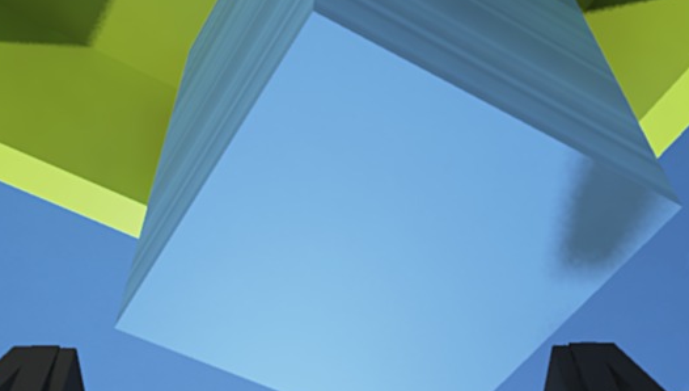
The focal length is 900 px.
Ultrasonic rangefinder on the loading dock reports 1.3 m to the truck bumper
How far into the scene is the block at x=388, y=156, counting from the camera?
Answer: ~0.075 m.
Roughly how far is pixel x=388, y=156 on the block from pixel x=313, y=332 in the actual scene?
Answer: ~0.022 m.
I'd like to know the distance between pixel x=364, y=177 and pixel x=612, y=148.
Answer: ~0.023 m.
